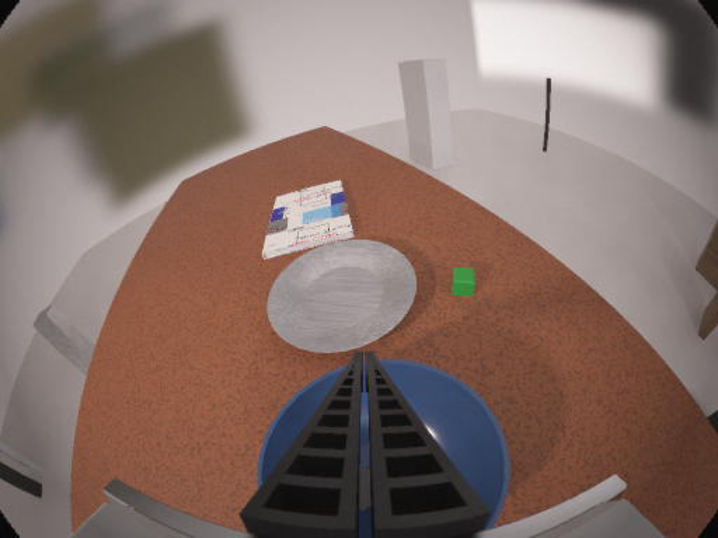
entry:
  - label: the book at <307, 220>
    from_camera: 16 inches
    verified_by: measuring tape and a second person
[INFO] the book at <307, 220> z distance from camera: 16 inches
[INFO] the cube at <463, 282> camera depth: 10 inches
